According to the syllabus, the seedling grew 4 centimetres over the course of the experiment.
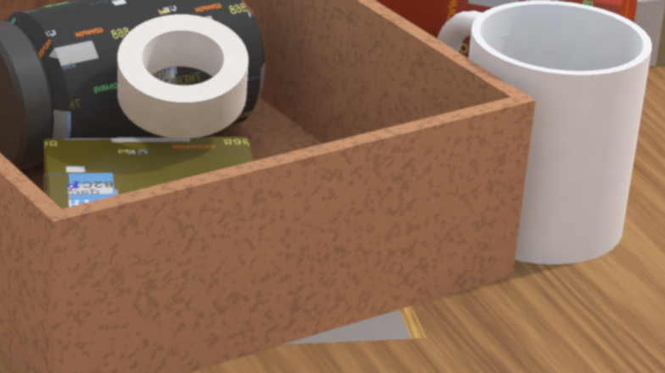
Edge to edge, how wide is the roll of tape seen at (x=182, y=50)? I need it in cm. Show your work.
Distance ~ 82.1 cm
Endpoints: (117, 76), (247, 76)
Span in the image = 247 - 117 = 130 px
Focal length ~ 2140 px
True span = distance * span in the image / focal length = 82.1 * 130 / 2140 = 5.0 cm
